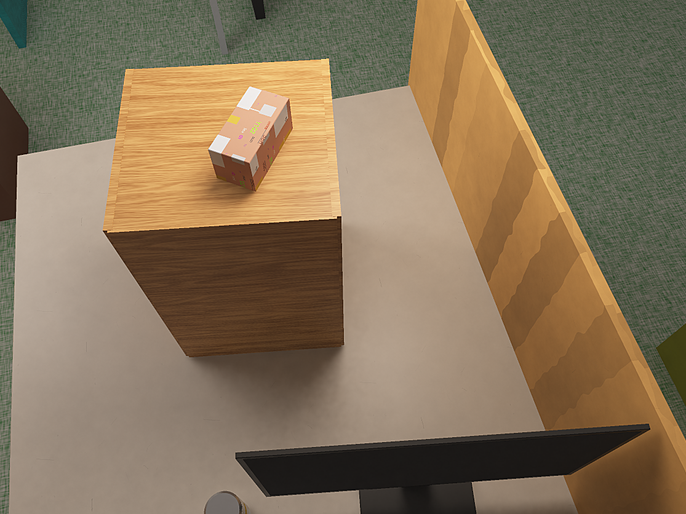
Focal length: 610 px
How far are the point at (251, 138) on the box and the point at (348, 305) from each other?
Straight line: 600 millimeters.

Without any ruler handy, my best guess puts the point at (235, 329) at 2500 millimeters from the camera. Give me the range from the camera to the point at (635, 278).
2386 millimeters or so.

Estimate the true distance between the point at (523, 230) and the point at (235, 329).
Approximately 588 millimeters.

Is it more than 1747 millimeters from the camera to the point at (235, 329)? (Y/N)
N

